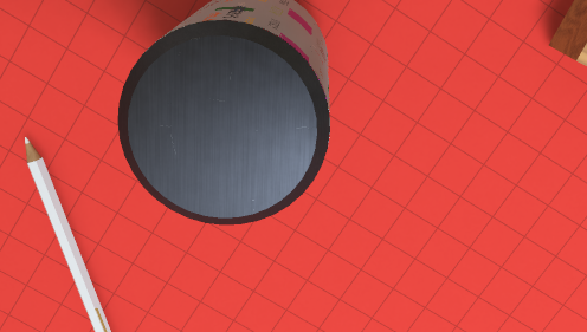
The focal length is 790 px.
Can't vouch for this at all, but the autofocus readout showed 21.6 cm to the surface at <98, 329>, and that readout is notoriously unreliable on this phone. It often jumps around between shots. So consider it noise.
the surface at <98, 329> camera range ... 39.5 cm.
